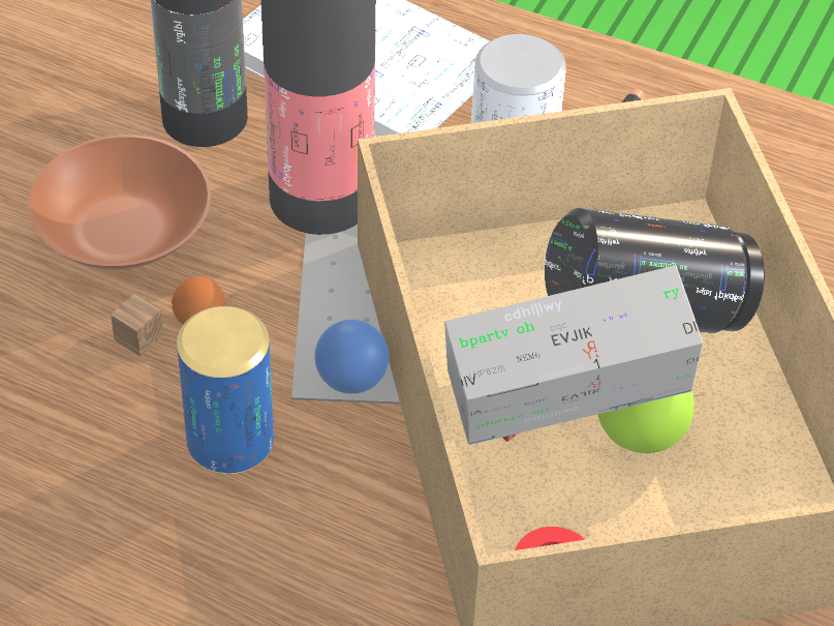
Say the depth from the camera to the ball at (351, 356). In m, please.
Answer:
1.46m.
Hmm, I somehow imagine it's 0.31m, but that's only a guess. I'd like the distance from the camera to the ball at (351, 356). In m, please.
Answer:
1.46m.
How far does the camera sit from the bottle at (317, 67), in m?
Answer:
1.48m.
